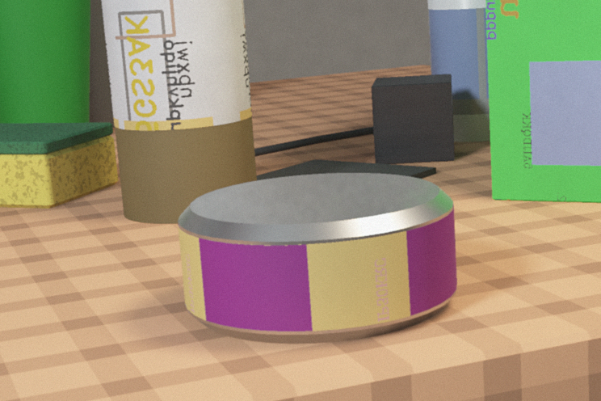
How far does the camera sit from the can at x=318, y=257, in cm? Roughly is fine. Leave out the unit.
34
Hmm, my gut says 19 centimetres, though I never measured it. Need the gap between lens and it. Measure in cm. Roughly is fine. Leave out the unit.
34
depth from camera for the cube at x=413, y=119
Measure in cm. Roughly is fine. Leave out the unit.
63
